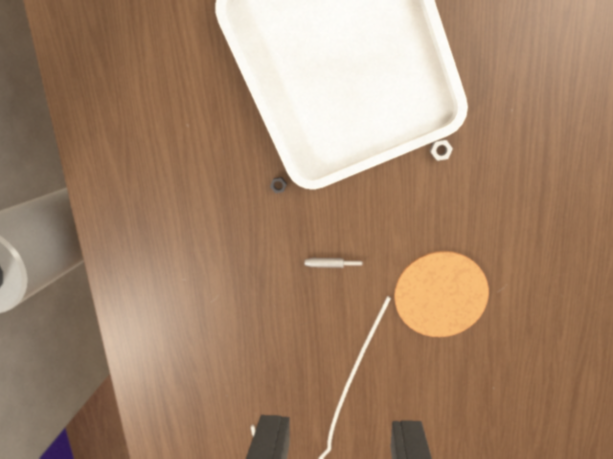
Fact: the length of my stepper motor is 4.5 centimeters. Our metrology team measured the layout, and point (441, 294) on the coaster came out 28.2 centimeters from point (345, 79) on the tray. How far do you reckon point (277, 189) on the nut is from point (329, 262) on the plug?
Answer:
approximately 10.8 centimeters
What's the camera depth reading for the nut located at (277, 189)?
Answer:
approximately 52.6 centimeters
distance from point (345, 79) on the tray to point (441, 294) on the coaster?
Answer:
28.2 centimeters
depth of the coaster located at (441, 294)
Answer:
approximately 54.7 centimeters
